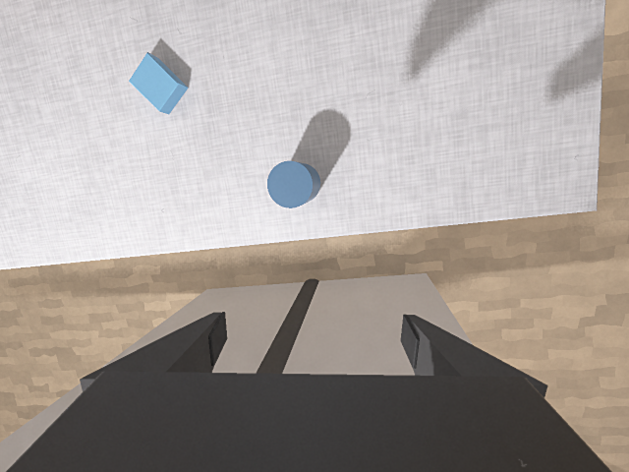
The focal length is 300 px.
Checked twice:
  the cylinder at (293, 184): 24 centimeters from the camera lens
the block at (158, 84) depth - 27.3 centimeters.
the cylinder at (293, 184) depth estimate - 24 centimeters.
